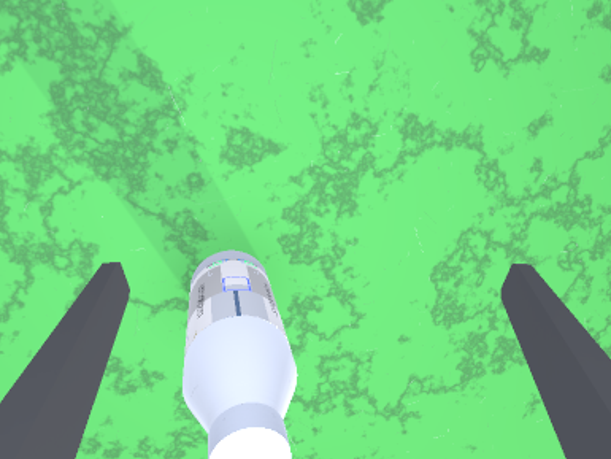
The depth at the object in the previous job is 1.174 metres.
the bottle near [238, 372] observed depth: 0.179 metres
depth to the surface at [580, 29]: 0.294 metres
